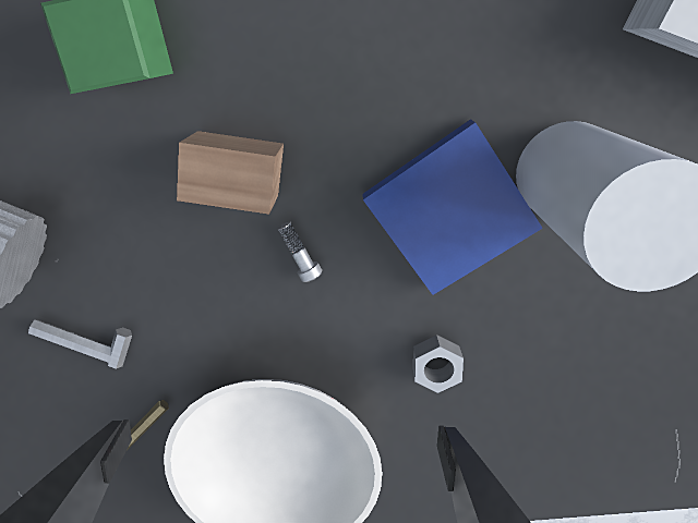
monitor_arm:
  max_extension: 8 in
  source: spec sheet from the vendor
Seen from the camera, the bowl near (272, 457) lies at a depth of 10 in.
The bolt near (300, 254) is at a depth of 9 in.
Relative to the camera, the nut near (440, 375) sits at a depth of 9 in.
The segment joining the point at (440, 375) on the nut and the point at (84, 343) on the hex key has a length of 6 in.
